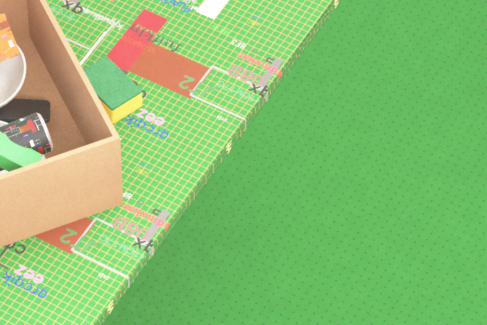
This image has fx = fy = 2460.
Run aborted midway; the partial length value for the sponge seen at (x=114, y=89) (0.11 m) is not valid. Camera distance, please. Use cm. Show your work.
Actual size ≈ 10.7 cm
Edge pixels: (98, 60), (130, 112)
Size in the image = sqrt((130 - 98)^2 + (112 - 60)^2) = 61 px
Depth = focal length * actual size / size in the image = 2460 * 10.7 / 61 = 431.5 cm
